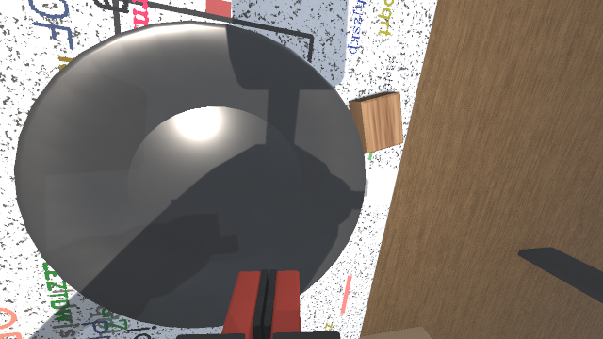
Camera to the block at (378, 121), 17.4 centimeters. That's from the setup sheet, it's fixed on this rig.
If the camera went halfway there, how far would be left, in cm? 8.7
